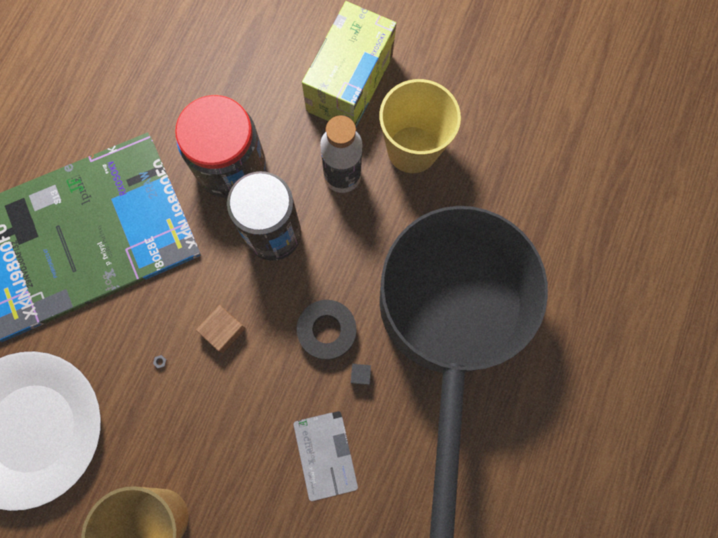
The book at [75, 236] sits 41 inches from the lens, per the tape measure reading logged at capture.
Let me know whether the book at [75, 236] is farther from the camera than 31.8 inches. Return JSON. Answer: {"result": true}
